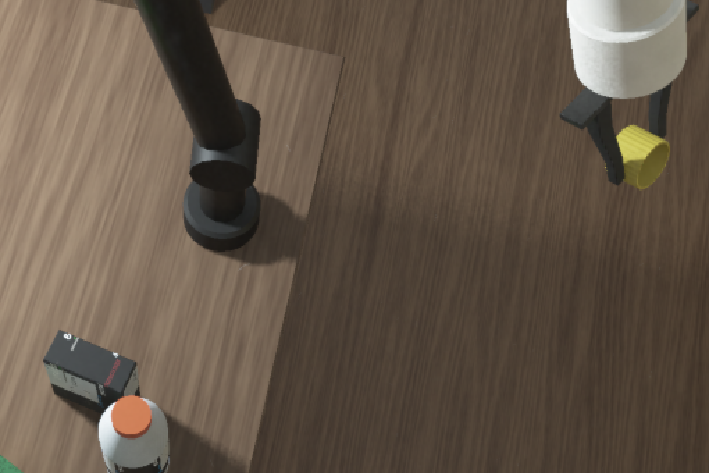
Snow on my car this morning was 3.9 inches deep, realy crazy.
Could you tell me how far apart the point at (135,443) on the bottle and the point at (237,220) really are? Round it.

Roughly 10 inches

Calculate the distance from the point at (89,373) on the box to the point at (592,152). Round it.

Roughly 54 inches

